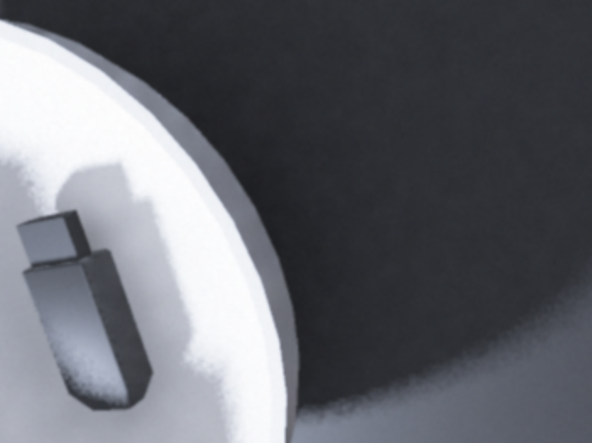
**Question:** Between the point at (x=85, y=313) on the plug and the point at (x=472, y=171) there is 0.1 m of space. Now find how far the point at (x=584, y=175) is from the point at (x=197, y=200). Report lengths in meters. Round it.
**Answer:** Approximately 0.09 m.

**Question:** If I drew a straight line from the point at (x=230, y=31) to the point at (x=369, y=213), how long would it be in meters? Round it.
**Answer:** Approximately 0.05 m.

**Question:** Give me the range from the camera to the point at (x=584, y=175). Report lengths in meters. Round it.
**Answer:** Approximately 0.16 m.

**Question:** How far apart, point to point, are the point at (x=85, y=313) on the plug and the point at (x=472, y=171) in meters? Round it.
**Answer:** 0.1 m.

